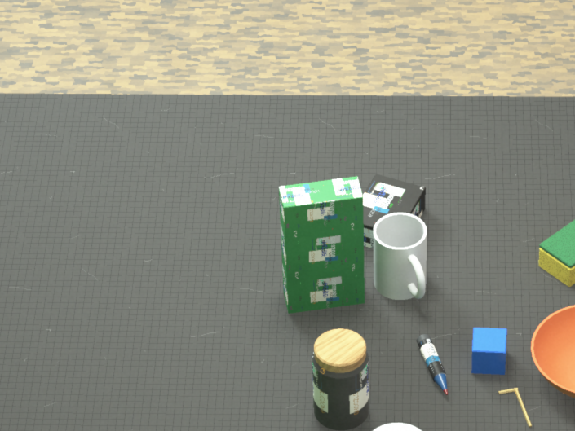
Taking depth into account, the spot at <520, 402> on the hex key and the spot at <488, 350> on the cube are 0.08 metres apart.
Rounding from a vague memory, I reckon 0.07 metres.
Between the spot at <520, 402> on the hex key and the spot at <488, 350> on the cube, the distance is 0.08 metres.
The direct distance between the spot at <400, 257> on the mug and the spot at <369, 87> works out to 1.72 metres.
